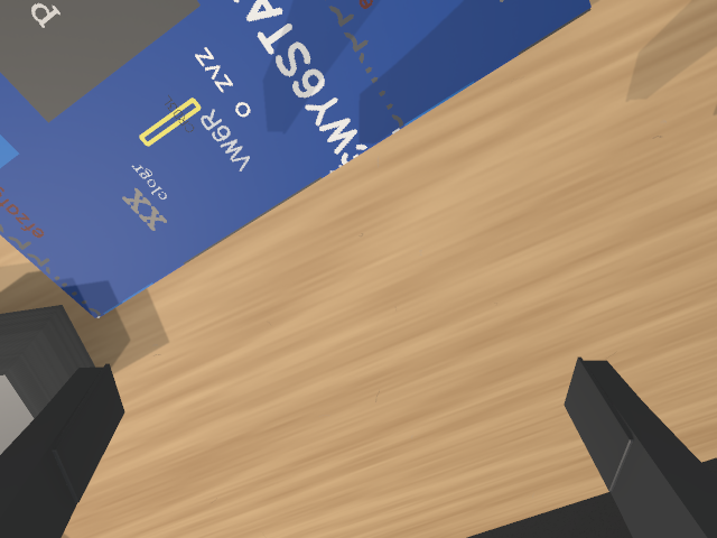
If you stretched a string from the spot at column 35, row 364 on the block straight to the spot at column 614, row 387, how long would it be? Roughly 7.5 inches
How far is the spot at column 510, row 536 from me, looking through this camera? Roughly 53.7 inches
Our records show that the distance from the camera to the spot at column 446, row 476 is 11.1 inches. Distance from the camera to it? 11.1 inches
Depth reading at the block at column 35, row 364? Roughly 7.4 inches
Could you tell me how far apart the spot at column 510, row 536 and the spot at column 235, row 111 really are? Roughly 61.1 inches
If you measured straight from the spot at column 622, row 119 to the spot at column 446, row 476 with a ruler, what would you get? Roughly 8.1 inches
